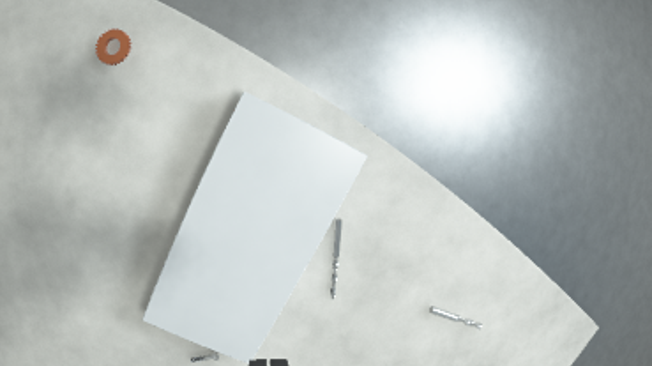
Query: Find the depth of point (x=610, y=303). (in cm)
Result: 150
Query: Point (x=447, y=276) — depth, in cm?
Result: 36
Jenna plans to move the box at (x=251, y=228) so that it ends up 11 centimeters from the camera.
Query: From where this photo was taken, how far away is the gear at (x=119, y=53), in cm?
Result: 26
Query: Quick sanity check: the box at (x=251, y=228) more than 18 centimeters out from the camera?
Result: yes
